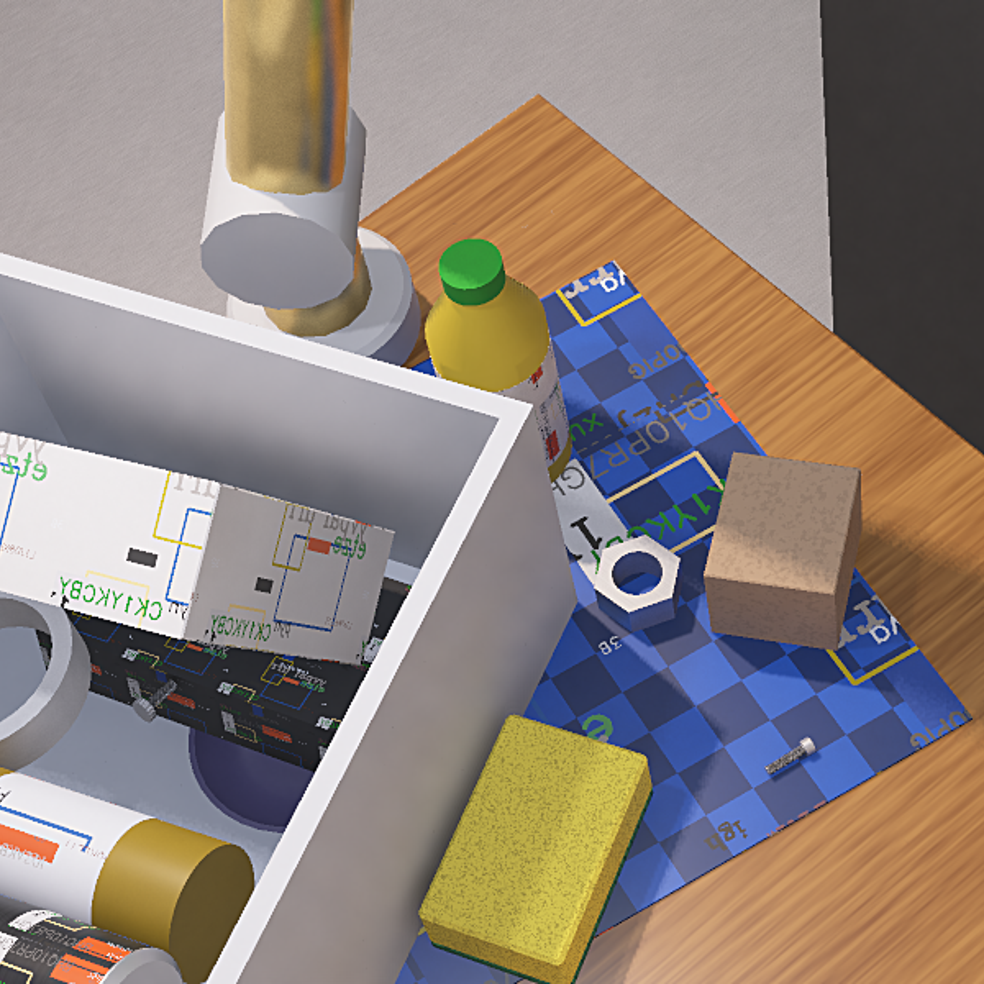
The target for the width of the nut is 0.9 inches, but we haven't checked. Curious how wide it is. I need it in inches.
1.7 inches

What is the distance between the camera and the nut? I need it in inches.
45.4 inches

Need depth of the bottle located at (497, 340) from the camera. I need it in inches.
43.3 inches

